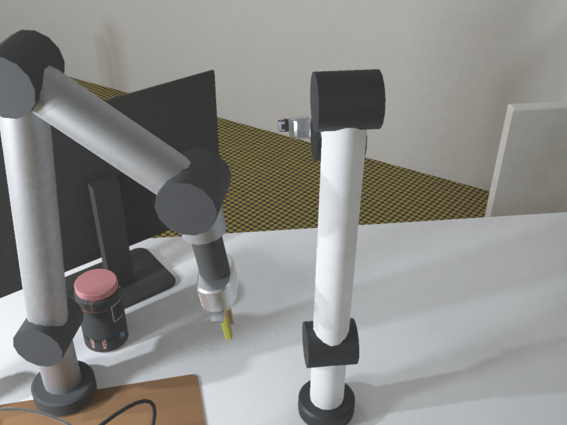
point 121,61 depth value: 3.73 m
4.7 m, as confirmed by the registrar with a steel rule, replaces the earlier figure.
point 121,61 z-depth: 4.7 m
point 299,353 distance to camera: 1.77 m
